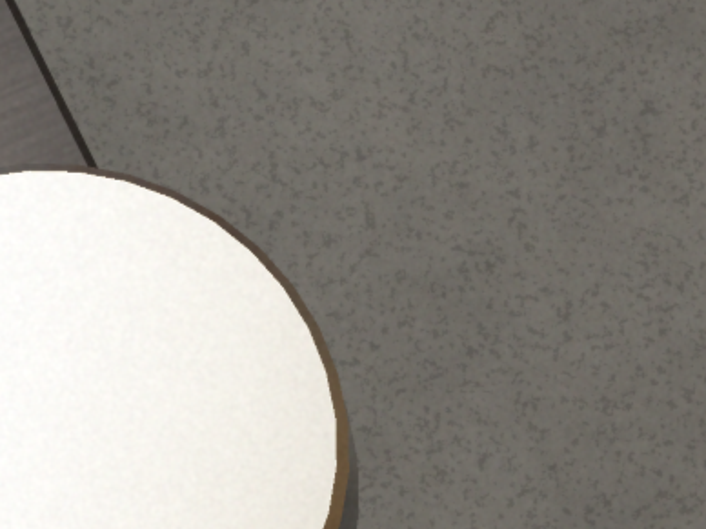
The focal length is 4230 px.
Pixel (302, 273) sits 156.8 cm from the camera.
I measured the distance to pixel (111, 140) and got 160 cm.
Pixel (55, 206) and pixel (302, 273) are 99.3 cm apart.
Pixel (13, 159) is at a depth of 75.2 cm.
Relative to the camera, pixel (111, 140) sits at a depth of 160 cm.
